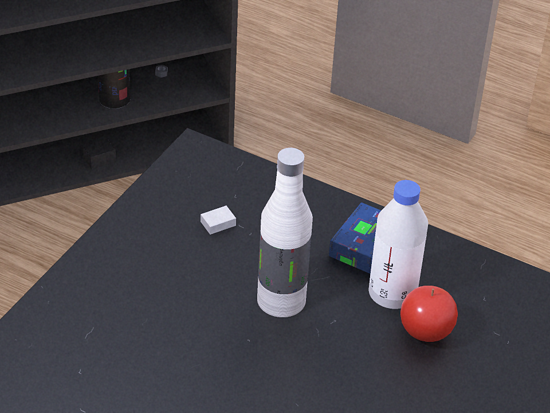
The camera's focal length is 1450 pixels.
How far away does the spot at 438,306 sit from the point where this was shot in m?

1.7

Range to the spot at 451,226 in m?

3.08

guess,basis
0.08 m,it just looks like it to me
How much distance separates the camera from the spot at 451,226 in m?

3.08

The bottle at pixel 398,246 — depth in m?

1.71

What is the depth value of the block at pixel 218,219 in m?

1.86

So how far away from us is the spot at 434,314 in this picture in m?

1.7

